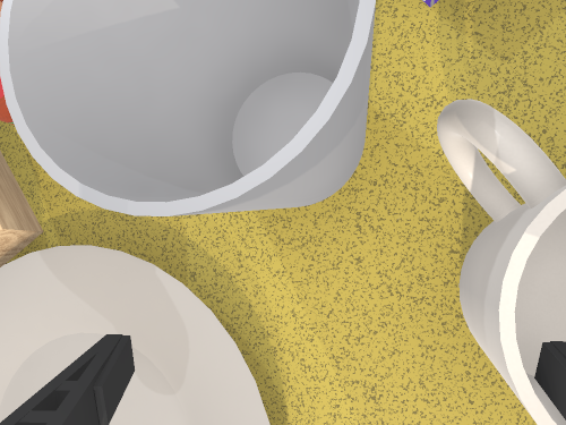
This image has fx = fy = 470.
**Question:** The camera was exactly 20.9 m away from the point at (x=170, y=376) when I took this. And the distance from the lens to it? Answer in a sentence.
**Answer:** About 20.9 cm, going by the photo. Is 20.9 m a typo?

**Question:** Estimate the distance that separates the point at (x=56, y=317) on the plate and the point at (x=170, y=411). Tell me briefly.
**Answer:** About 7.4 cm apart.

